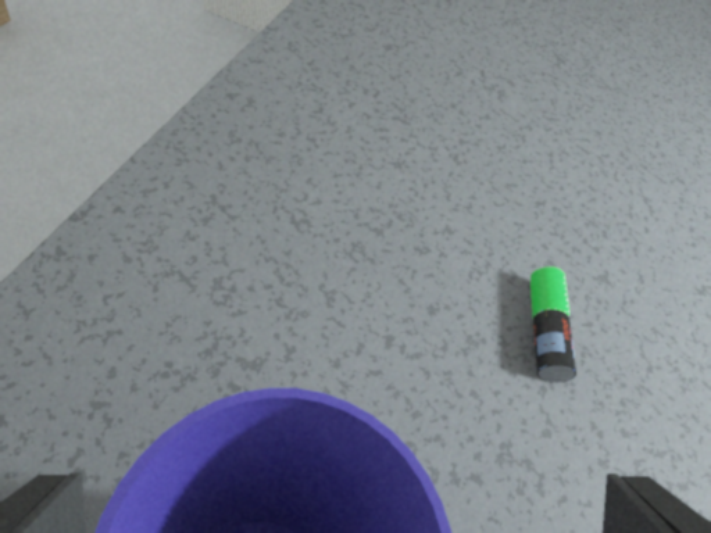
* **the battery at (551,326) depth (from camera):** 30.4 cm
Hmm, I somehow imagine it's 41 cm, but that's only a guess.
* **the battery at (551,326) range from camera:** 30.4 cm
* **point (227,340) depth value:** 27.5 cm
